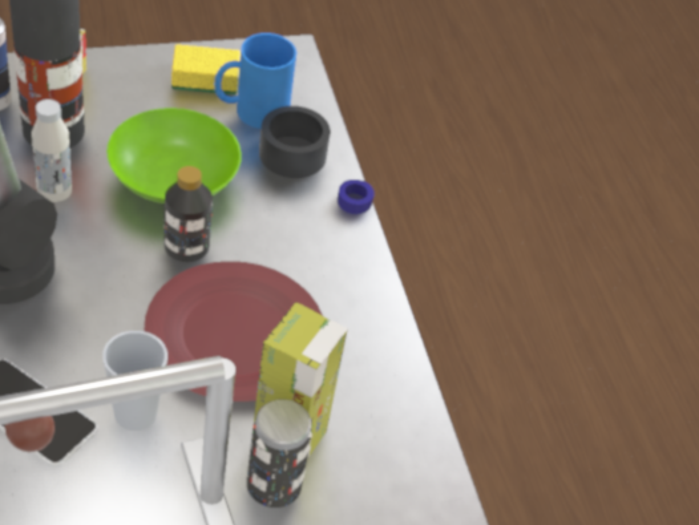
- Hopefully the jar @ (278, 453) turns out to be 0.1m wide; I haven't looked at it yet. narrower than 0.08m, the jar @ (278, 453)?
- yes
